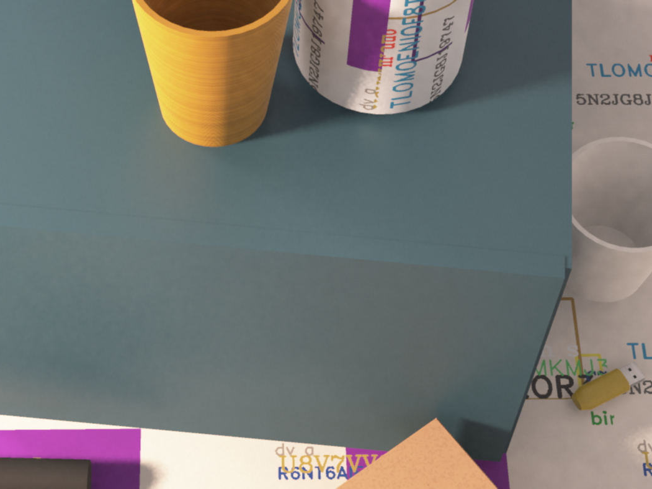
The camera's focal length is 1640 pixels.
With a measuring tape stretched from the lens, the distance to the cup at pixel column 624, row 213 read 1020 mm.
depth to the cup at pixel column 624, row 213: 1020 mm.
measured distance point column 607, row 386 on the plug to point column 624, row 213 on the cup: 117 mm.
